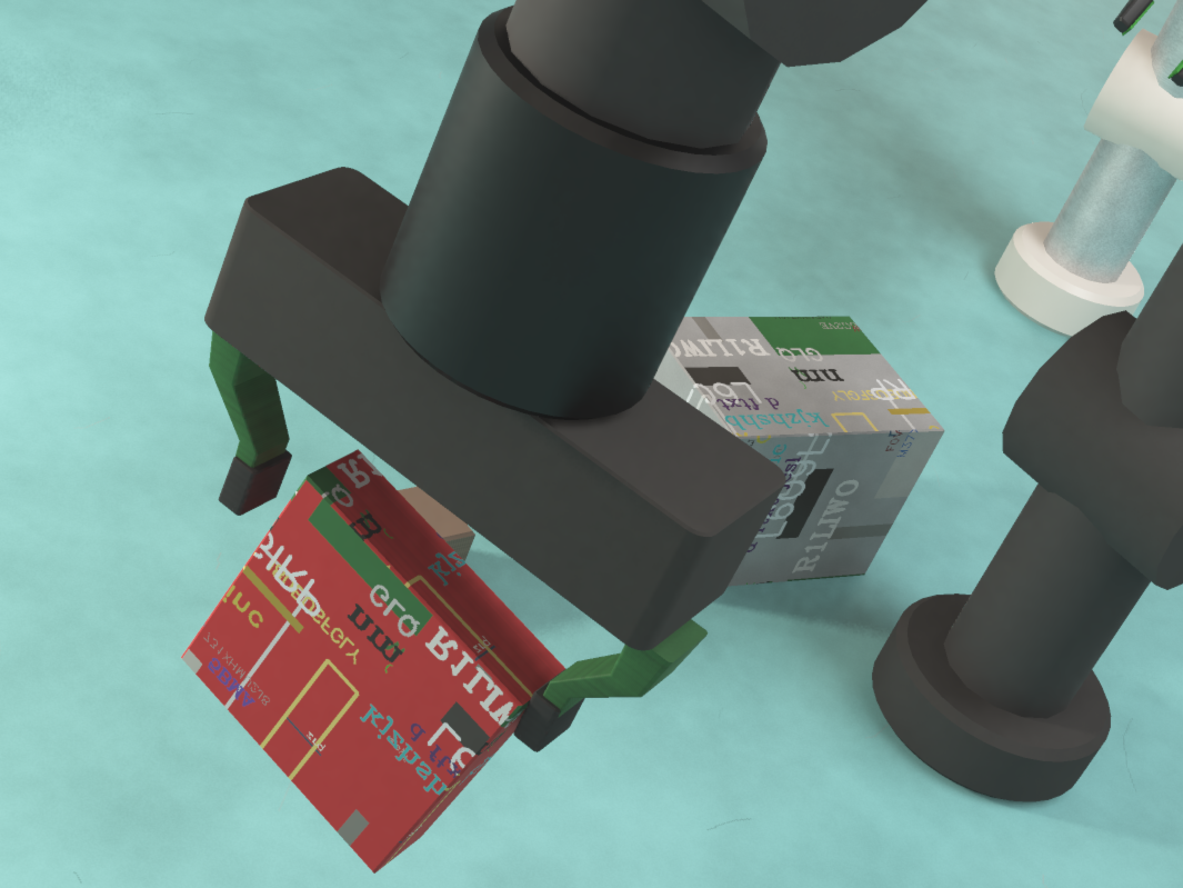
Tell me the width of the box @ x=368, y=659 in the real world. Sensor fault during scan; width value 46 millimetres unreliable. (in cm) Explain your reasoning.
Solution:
Depth: about 59.2 cm
Edges: (258, 547), (475, 776)
Size in the image = sqrt((475 - 258)^2 + (776 - 547)^2) = 315 px
Focal length: about 2100 px
Real size = depth * size in the image / focal length = 59.2 * 315 / 2100 = 8.9 cm
